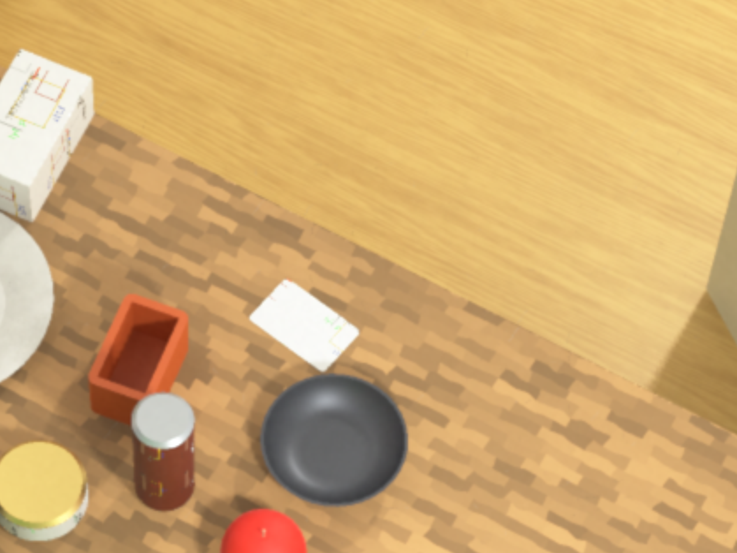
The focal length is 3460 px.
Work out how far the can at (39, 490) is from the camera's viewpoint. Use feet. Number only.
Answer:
9.8
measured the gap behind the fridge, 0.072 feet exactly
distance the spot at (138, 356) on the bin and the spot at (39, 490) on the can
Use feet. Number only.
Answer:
0.6
